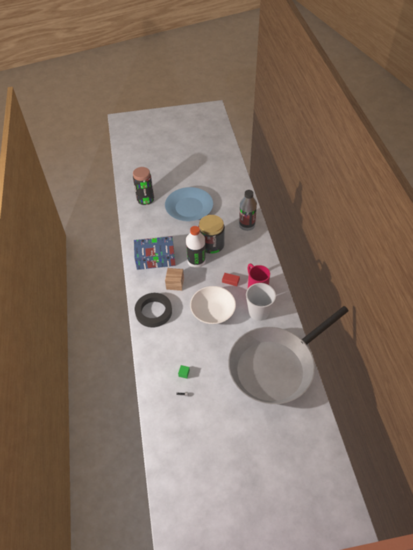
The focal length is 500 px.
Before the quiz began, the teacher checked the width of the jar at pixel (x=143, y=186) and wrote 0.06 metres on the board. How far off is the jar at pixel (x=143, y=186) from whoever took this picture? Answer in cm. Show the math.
Physical span = 6.0 cm (from the question)
Endpoints: (134, 187), (152, 184)
Span in pixels = sqrt((152 - 134)**2 + (187 - 184)**2) = 18 px
Distance from the camera = focal length * physical span / span in pixels = 500 * 6.0 / 18 = 166.7 cm
